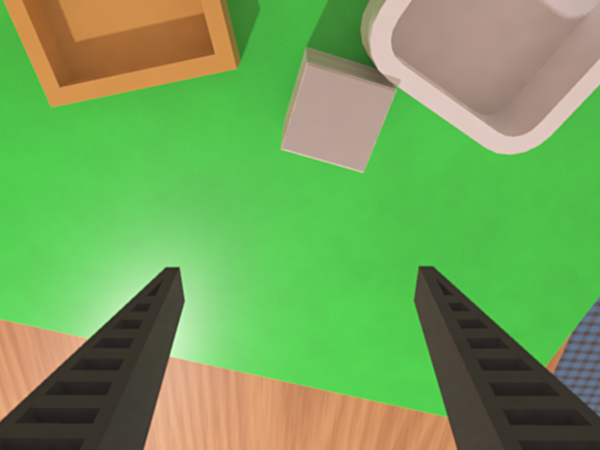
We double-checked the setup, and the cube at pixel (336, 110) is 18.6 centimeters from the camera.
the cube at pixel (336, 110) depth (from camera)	18.6 centimeters
